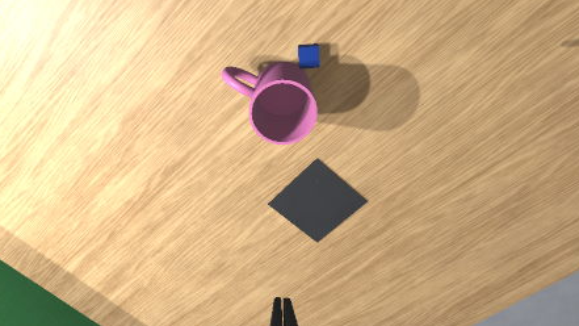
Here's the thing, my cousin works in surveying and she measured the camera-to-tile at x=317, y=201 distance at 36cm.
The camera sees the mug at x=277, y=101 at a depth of 31.3cm.
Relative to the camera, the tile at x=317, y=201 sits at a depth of 36cm.
